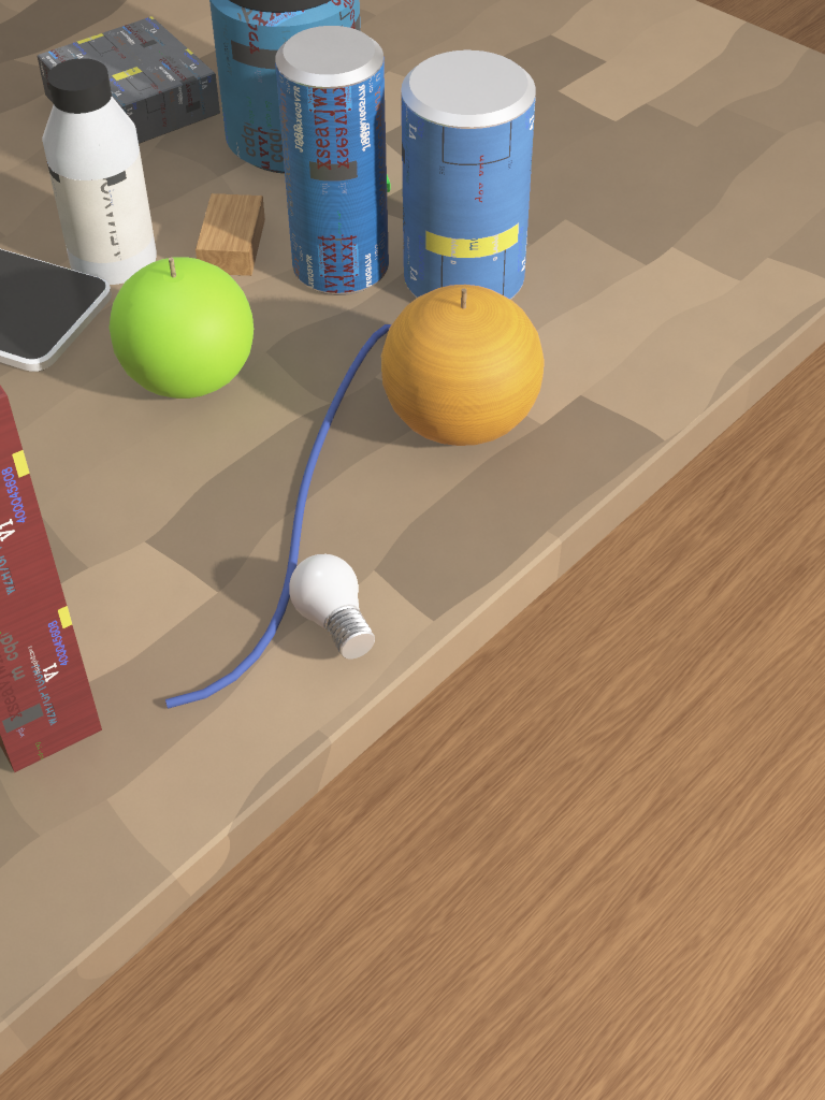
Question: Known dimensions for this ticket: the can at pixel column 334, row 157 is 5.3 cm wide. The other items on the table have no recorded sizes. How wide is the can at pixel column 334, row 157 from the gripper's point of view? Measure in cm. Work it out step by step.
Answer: Actual size = 5.3 cm (your figure)
Answer: 5.3 cm
